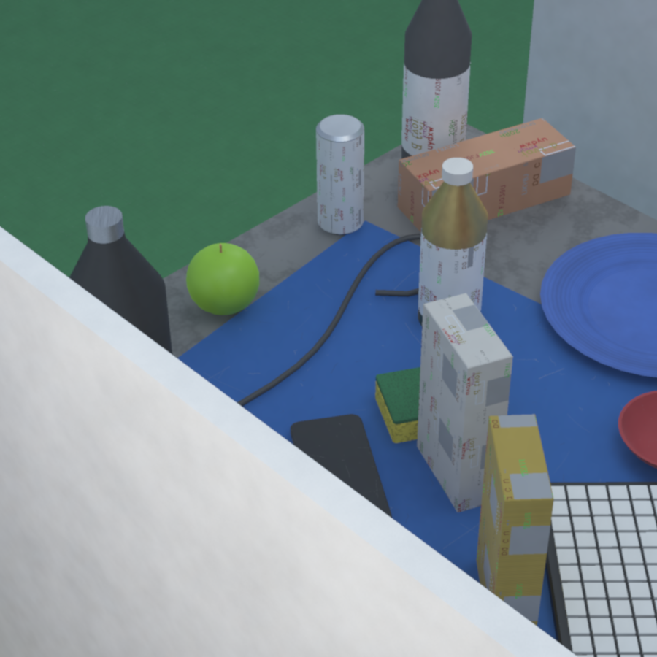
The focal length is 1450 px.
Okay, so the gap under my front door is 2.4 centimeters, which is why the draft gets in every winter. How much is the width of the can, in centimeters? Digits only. 5.2
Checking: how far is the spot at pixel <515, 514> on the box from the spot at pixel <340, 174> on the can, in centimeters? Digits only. 59.6
